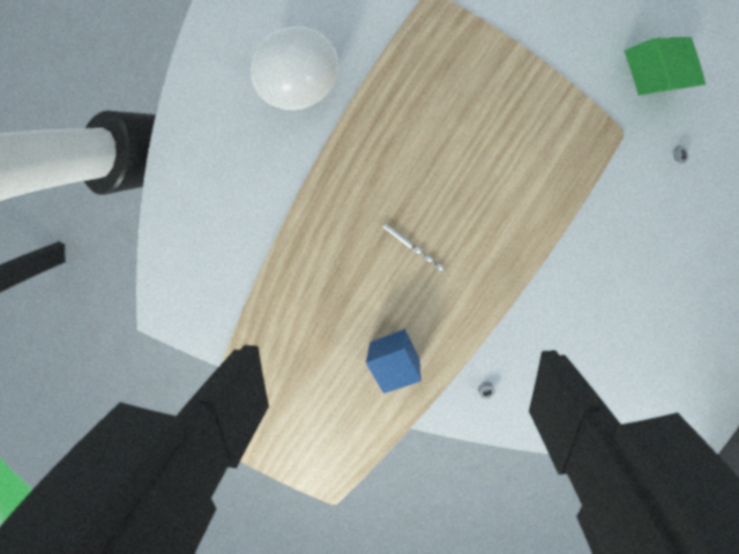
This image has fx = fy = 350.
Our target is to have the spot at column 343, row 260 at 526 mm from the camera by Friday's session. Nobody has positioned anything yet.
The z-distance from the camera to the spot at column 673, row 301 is 287 mm.
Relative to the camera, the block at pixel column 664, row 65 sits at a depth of 175 mm.
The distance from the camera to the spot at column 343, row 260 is 309 mm.
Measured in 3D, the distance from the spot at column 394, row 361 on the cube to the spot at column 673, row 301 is 319 mm.
